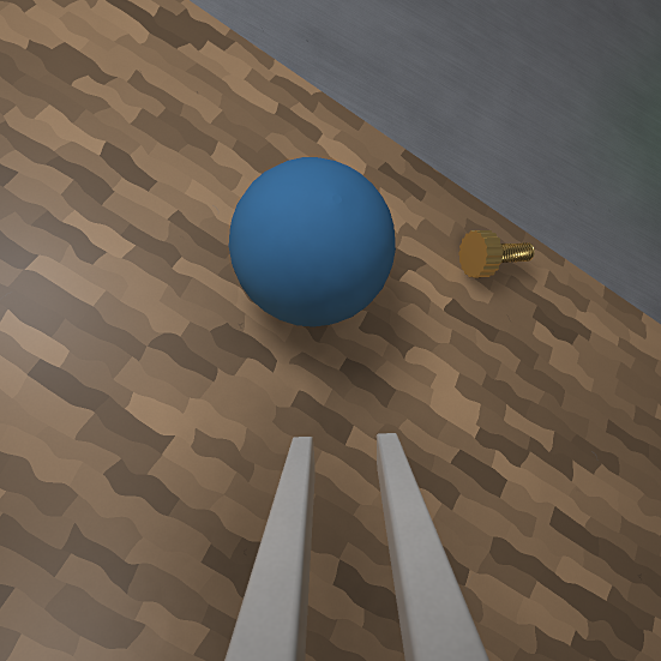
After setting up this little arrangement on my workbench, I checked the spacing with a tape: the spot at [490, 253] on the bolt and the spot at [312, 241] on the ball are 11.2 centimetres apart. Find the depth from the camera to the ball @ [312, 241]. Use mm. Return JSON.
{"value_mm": 163}
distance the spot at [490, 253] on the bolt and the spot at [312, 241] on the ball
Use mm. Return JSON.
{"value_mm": 112}
